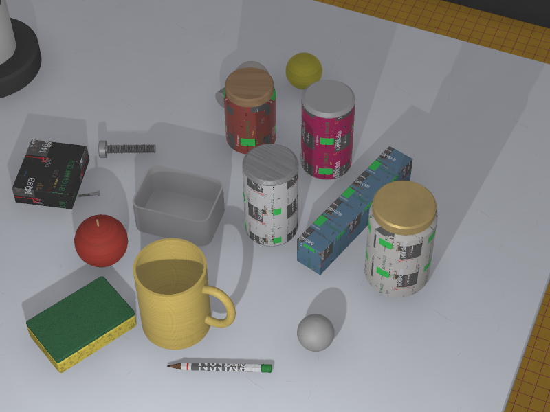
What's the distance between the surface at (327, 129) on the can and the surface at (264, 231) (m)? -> 0.15
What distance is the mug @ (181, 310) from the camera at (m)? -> 1.31
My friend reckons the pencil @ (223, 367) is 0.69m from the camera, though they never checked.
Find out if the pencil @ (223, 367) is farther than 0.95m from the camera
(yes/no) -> yes
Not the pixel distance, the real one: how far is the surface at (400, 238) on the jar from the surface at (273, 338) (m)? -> 0.19
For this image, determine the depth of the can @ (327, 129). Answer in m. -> 1.45
